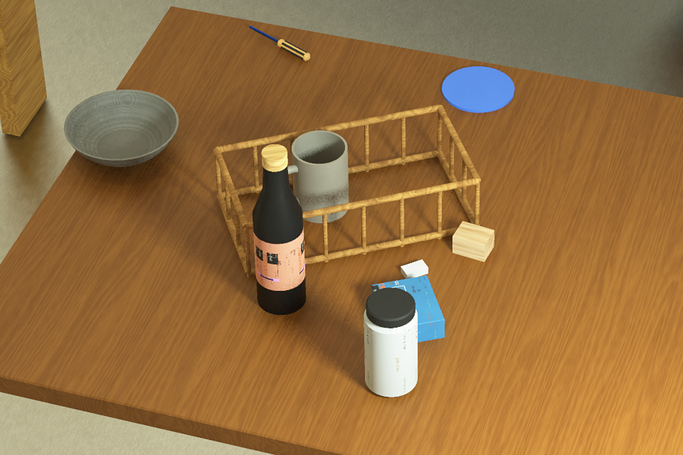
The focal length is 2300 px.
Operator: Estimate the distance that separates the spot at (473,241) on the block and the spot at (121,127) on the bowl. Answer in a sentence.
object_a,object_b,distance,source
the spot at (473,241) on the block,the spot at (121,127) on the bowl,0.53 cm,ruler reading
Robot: About 0.53 m, going by the photo. Is 0.53 cm a typo?
